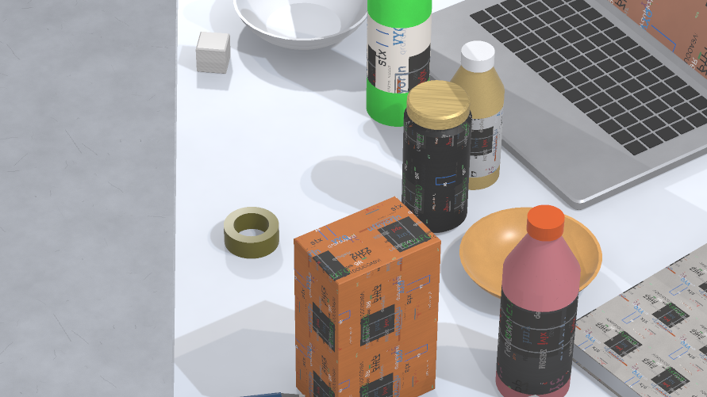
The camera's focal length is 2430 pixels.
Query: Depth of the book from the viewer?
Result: Approximately 208 cm.
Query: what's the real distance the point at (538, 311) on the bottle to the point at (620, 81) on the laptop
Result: Approximately 46 cm.
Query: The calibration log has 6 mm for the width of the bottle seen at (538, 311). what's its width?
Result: I think there's been a mix-up: it looks like 6 cm, not 6 mm.
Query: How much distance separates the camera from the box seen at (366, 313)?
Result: Approximately 194 cm.
